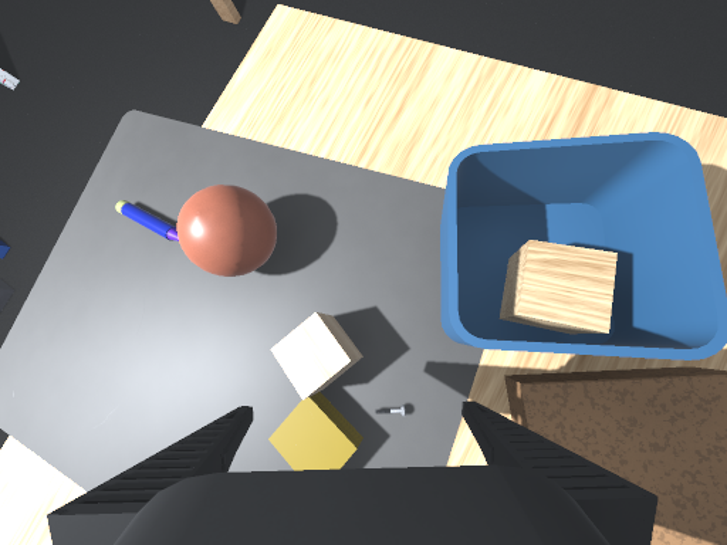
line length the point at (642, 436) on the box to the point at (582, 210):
13.7 centimeters.
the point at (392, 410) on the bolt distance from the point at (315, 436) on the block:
5.2 centimeters.
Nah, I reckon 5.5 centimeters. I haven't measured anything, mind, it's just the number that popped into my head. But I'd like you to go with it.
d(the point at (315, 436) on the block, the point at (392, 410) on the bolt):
5.2 centimeters.
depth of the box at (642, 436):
14.9 centimeters.
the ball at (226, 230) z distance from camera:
19.2 centimeters.
